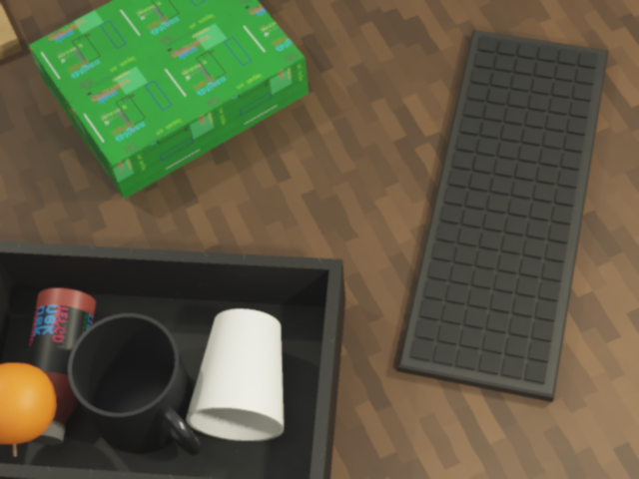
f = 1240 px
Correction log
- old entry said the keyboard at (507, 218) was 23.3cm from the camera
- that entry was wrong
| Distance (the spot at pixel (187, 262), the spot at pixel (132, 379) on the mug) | 11.3cm. |
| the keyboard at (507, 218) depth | 108.6cm. |
